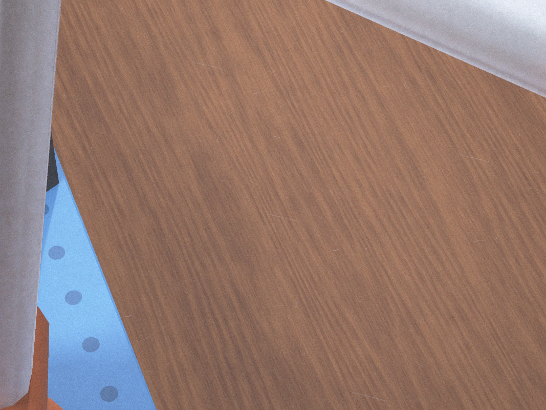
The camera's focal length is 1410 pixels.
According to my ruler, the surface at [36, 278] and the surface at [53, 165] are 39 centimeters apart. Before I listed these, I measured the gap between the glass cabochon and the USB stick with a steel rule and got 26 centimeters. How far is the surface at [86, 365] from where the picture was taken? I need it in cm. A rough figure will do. Depth: 110 centimeters.
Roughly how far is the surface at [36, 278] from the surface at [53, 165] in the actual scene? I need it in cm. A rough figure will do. The answer is 39 centimeters.
